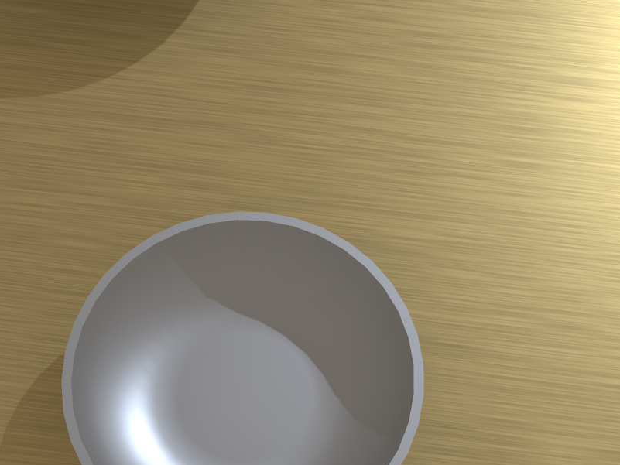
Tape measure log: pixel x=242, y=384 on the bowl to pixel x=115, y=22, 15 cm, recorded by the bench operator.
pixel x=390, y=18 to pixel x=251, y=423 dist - 16 cm
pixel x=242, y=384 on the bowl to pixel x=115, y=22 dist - 15 cm
